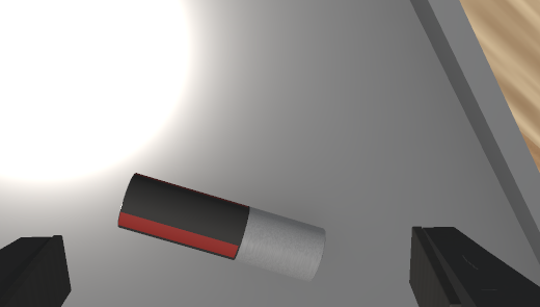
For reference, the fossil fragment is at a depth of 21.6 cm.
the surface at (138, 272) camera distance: 21.1 cm
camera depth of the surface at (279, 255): 18.9 cm
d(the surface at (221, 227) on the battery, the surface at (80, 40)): 7.3 cm
